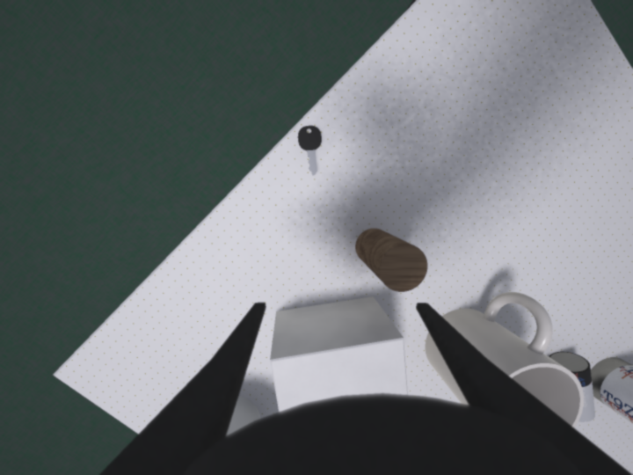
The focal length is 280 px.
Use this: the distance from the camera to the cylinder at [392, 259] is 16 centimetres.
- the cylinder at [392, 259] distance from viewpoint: 16 centimetres
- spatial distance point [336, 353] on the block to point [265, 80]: 86.4 centimetres
